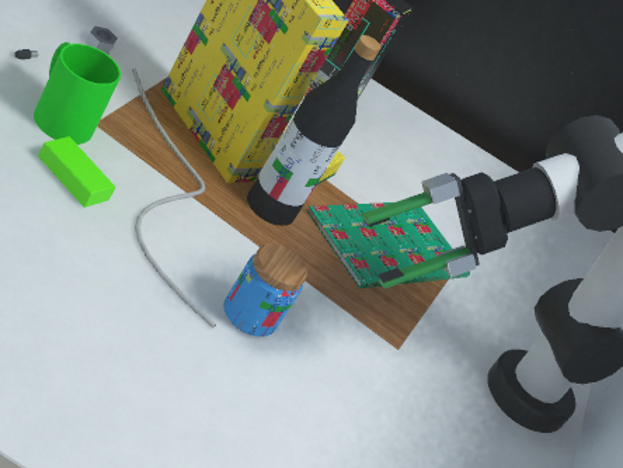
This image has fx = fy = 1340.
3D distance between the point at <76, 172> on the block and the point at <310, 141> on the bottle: 0.31m.
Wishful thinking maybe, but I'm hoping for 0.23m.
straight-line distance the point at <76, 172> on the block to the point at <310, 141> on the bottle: 0.31m.
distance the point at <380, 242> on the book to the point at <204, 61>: 0.37m.
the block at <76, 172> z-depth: 1.71m.
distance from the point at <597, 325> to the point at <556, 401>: 0.15m.
